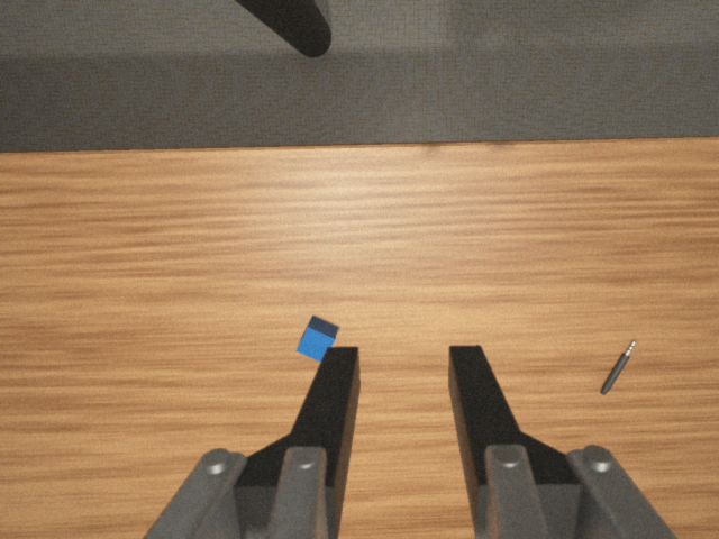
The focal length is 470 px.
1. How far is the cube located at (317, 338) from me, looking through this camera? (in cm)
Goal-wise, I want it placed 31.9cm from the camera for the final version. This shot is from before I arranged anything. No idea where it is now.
~36.2cm
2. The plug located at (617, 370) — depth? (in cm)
~37.8cm
